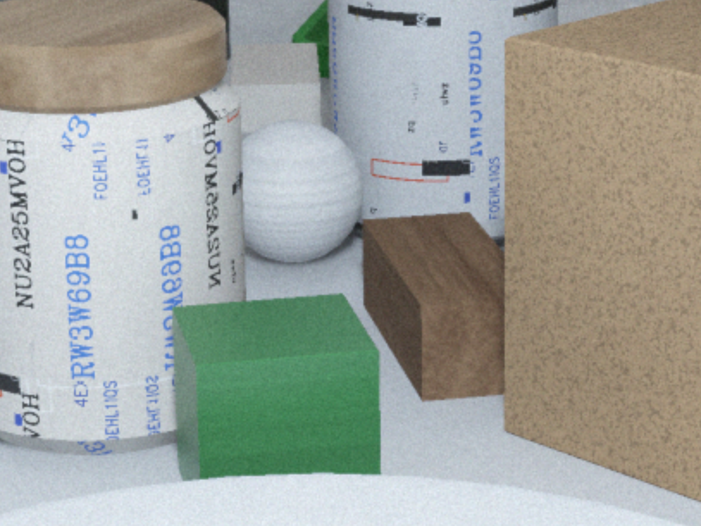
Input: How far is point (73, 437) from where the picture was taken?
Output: 21.4 inches
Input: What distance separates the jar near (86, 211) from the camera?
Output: 20.8 inches
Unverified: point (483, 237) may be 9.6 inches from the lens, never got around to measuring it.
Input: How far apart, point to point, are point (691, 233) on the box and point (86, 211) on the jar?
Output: 5.1 inches
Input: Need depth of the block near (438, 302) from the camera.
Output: 22.7 inches
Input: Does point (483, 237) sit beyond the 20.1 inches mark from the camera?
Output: Yes
